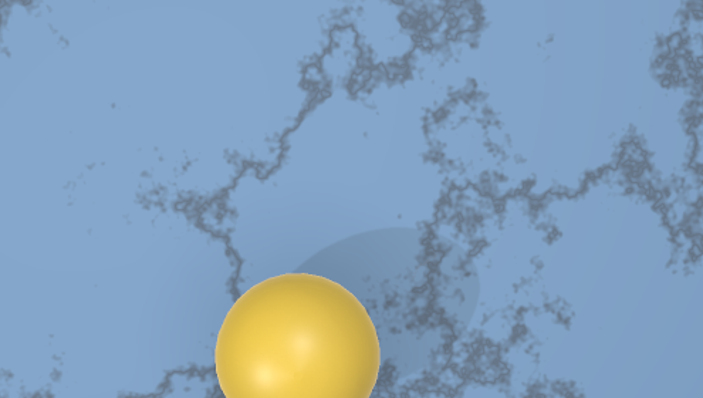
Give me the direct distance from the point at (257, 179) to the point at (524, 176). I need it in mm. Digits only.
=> 101
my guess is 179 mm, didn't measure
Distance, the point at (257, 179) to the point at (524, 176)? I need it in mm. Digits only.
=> 101
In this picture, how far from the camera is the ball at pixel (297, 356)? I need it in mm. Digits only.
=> 258
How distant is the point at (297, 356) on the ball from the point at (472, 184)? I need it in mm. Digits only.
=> 102
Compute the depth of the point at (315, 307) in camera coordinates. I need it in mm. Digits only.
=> 266
